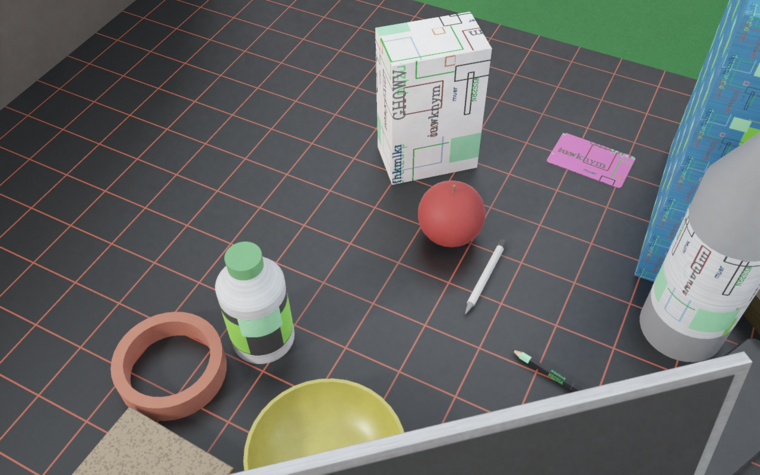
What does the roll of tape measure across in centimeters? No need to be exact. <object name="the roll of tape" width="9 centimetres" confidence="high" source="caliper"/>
9
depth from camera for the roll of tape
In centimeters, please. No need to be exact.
66
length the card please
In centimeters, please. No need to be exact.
8
